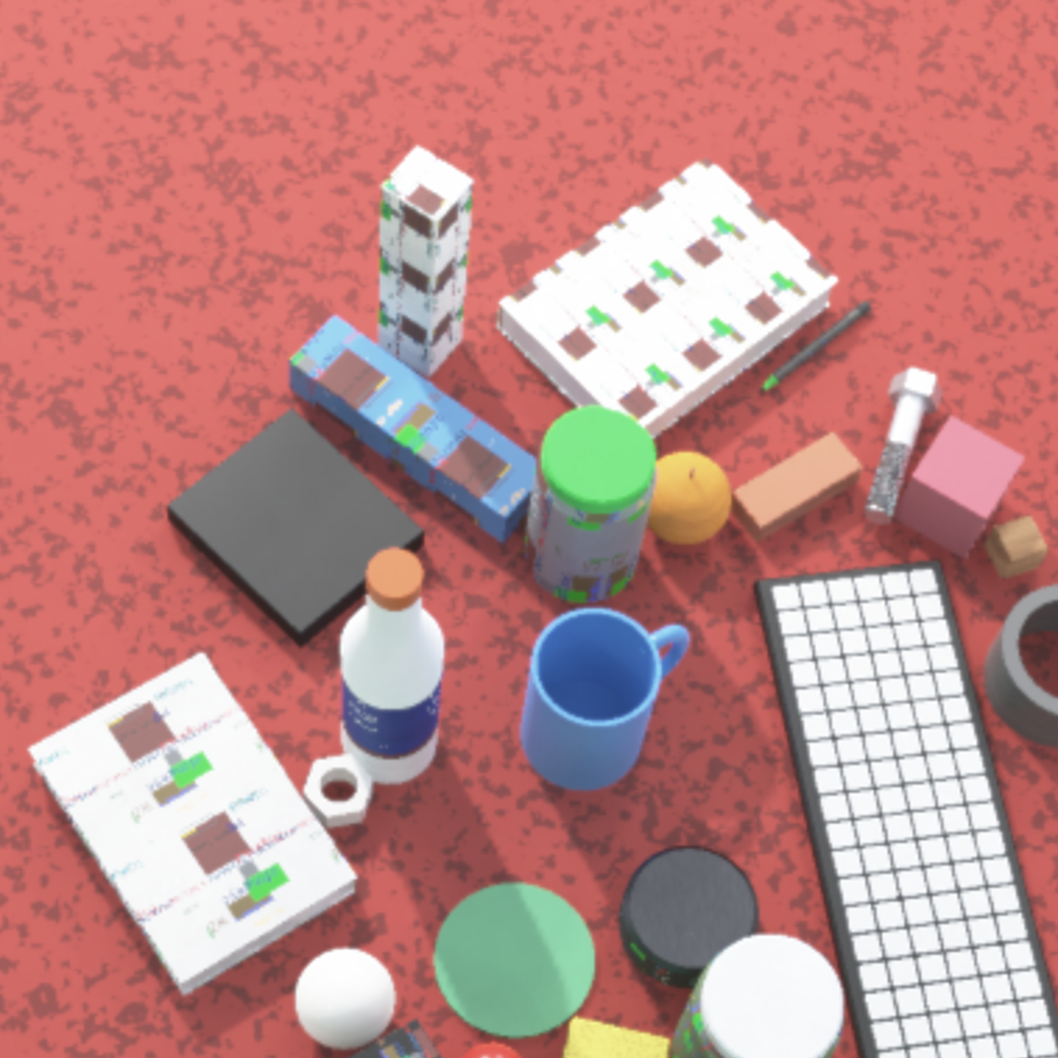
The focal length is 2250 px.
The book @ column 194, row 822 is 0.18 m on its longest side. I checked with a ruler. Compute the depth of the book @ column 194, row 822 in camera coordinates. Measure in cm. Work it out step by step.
Real size ≈ 18.0 cm (your figure)
Edge pixels: (117, 701), (272, 940)
Apparent size = √((272 − 117)² + (940 − 701)²) = 285 px
Depth = focal length × real size / apparent size = 2250 × 18.0 / 285 = 142.1 cm
